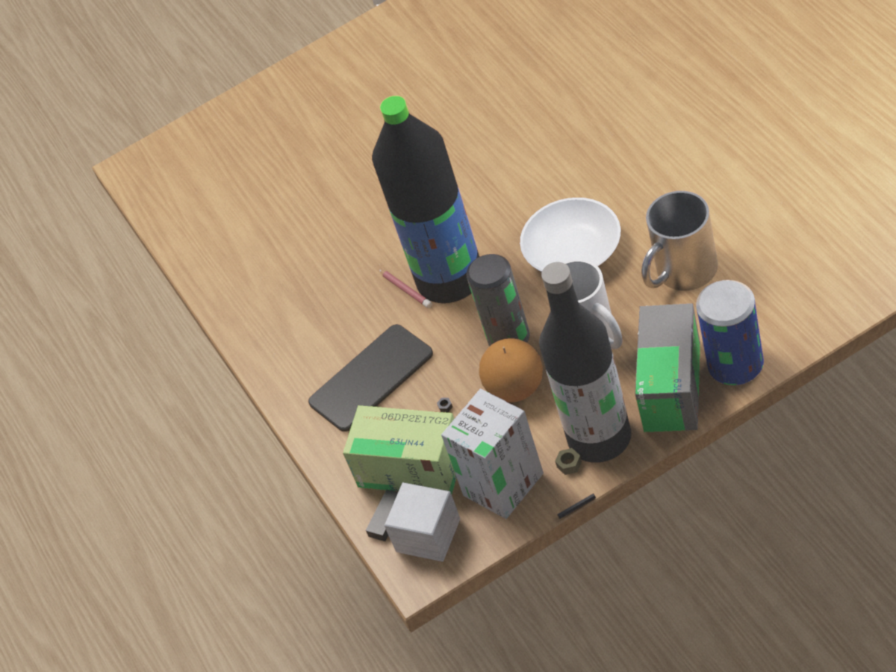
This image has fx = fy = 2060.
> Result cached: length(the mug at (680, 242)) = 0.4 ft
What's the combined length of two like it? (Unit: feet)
0.8 ft
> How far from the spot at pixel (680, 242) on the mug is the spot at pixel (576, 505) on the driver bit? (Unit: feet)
1.1 ft
